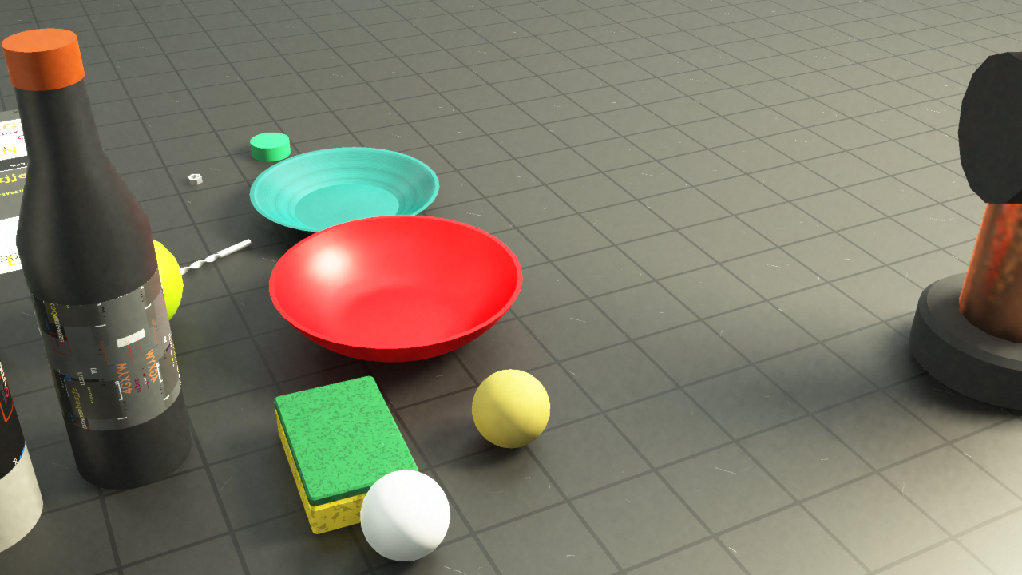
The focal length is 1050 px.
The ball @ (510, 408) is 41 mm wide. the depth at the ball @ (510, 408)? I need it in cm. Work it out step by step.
Physical size: about 4.1 cm (your figure)
Opposite edges: (472, 408), (549, 408)
Size in pixels = 549 - 472 = 77 px
Distance from the camera = focal length * physical size / size in pixels = 1050 * 4.1 / 77 = 55.9 cm
